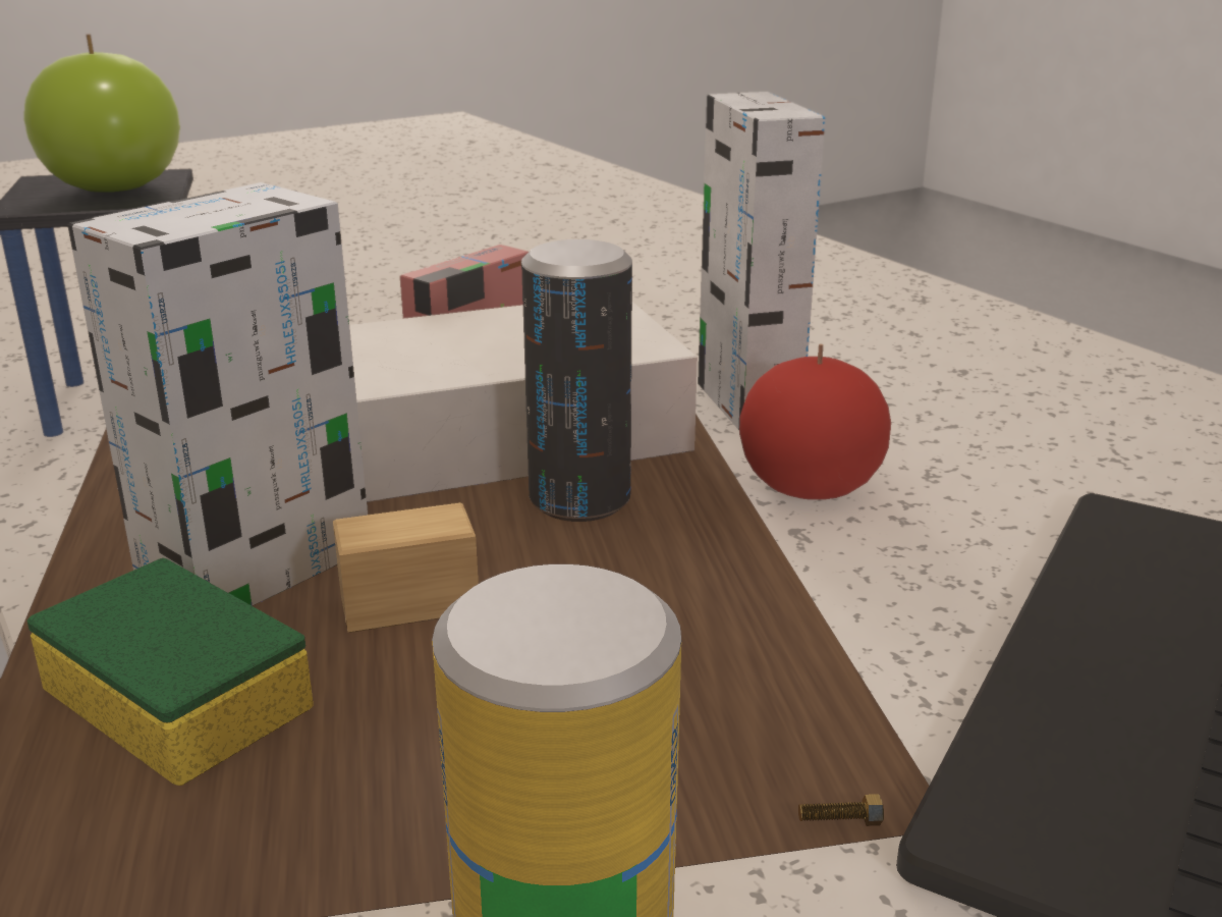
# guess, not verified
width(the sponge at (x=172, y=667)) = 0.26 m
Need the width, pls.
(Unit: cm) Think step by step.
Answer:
Depth ~ 48.8 cm
Edges: (113, 740), (222, 590)
Apparent size = sqrt((222 - 113)**2 + (740 - 590)**2) = 185 px
Focal length ~ 1250 px
Actual size = depth * apparent size / focal length = 48.8 * 185 / 1250 = 7.2 cm
